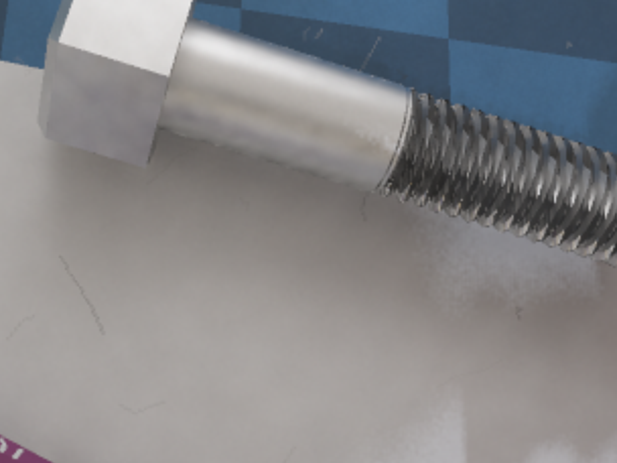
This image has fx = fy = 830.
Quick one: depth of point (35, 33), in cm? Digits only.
15.4
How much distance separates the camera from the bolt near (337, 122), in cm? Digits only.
13.6
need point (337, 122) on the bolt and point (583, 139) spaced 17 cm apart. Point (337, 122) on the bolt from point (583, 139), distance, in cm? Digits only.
6.7
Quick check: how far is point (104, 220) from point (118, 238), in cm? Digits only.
0.4
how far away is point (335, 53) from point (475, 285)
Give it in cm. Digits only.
5.4
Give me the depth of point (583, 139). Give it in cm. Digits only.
17.8
